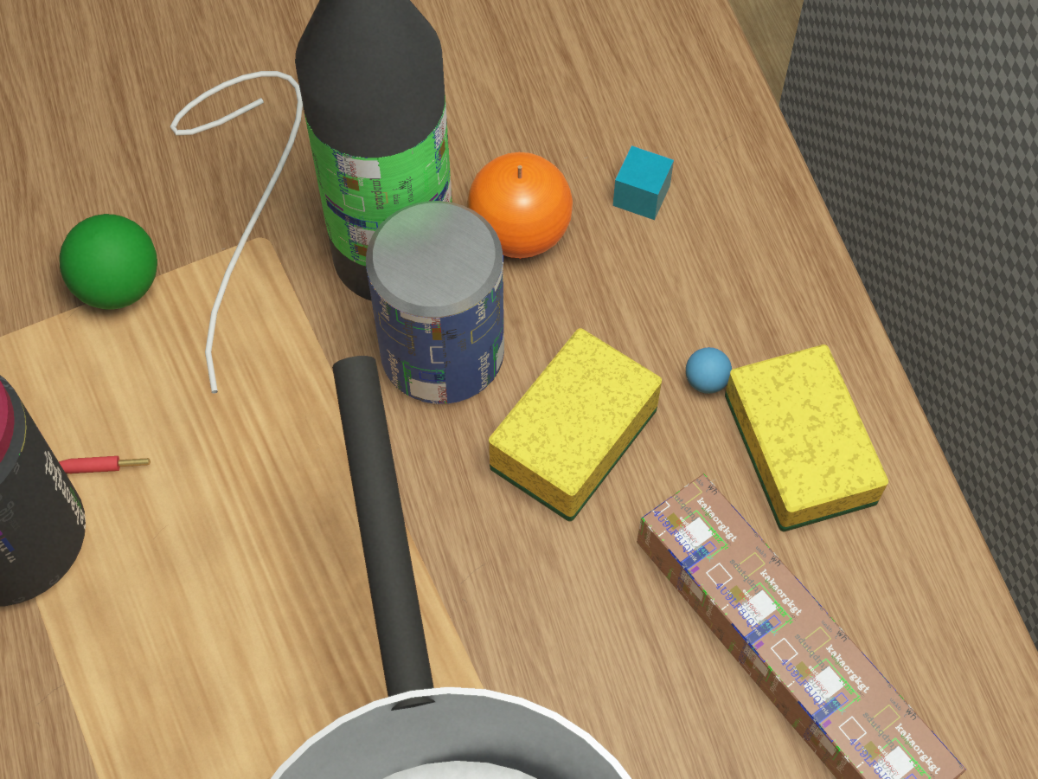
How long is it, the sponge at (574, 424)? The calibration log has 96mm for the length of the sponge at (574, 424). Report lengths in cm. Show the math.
True span ≈ 9.6 cm (given)
There's nothing to calculate: the length is 9.6 cm.
